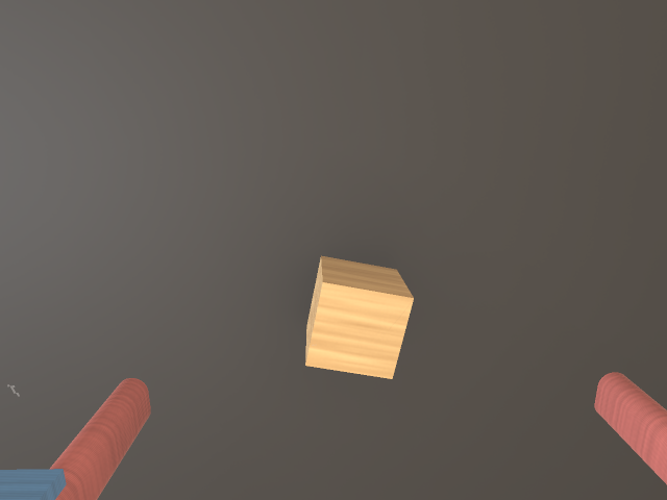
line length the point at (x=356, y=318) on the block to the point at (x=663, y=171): 11.3 cm.
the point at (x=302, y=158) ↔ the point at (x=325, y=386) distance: 8.2 cm.
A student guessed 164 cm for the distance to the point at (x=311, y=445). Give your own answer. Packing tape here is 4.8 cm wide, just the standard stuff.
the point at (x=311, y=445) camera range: 16.5 cm.
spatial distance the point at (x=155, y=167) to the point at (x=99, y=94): 2.6 cm.
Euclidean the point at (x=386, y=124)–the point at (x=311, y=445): 12 cm.
